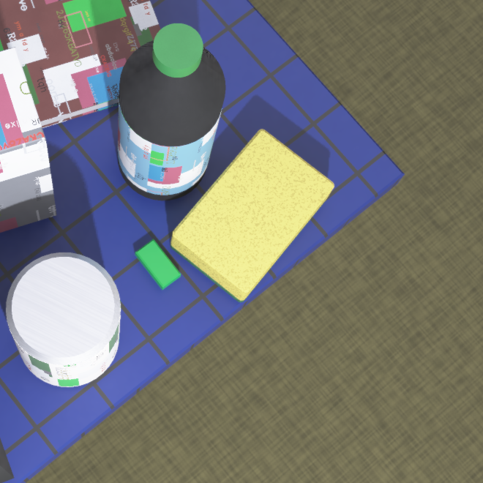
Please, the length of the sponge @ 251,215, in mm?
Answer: 111
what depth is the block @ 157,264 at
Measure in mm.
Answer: 872
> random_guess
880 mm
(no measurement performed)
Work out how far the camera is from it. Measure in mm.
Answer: 872
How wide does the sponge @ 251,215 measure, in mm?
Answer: 71
